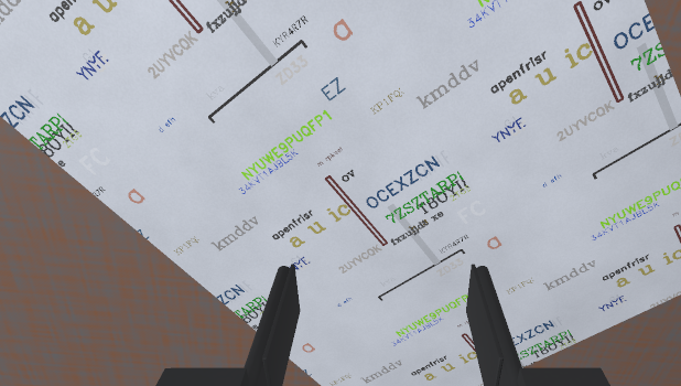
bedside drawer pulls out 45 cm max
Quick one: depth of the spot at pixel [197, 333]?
Around 22.9 cm.
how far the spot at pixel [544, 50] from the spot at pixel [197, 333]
Straight line: 20.2 cm.
